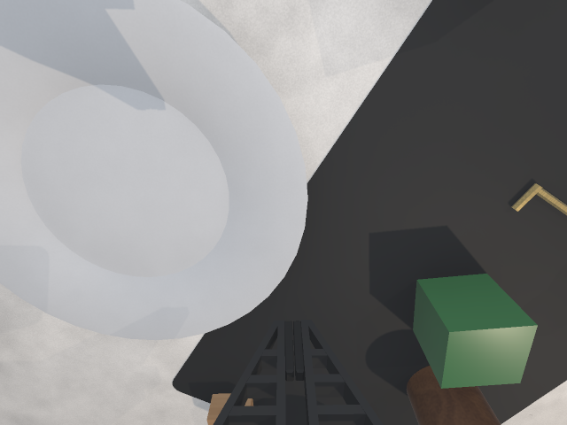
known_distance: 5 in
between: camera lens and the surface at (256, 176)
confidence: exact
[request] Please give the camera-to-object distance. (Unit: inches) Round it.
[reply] Using the given value, 5 in.
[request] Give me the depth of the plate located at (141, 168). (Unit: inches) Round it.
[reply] That's 5 in.
